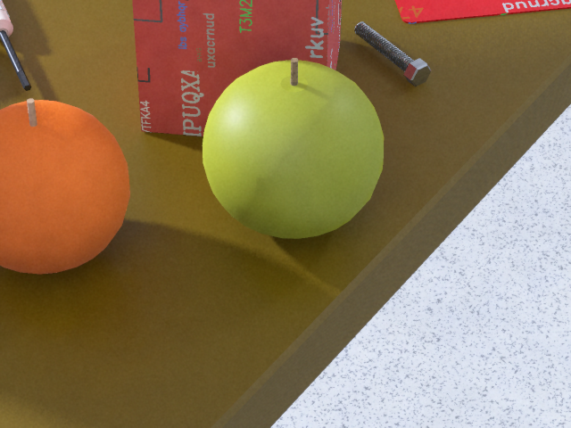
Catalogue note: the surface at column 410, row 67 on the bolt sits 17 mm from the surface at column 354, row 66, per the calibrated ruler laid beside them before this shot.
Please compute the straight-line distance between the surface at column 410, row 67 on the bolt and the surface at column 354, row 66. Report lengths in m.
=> 0.017
